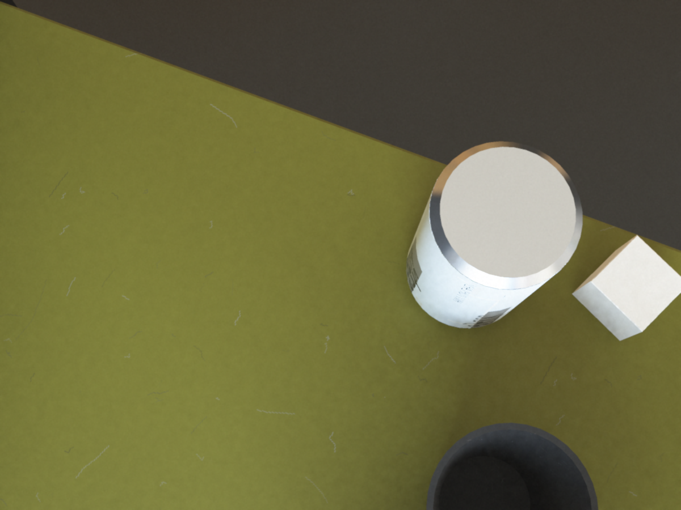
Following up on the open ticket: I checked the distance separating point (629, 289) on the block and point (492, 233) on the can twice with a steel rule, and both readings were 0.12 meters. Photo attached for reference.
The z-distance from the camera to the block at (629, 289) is 0.452 meters.
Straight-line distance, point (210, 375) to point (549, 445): 0.18 meters.
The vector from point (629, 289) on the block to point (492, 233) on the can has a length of 0.12 meters.
